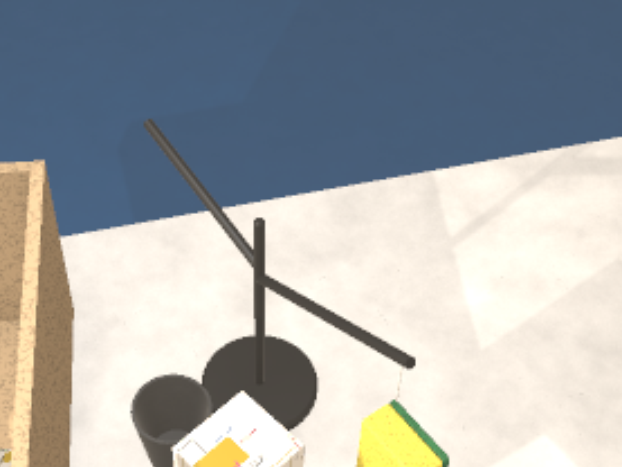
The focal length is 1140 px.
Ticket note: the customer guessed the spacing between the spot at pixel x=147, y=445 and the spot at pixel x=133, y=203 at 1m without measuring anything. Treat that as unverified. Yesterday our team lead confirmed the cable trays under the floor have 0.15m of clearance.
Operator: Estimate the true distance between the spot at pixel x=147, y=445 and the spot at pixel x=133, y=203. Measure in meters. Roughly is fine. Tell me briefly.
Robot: ~1.34m
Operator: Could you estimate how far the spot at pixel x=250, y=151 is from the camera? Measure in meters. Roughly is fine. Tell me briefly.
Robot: It's roughly 2.42m from the lens.
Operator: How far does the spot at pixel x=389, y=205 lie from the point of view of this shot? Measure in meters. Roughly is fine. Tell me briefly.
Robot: The spot at pixel x=389, y=205 sits about 1.29m away.
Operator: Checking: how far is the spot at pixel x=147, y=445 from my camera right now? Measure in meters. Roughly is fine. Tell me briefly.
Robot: Approximately 1.02m.
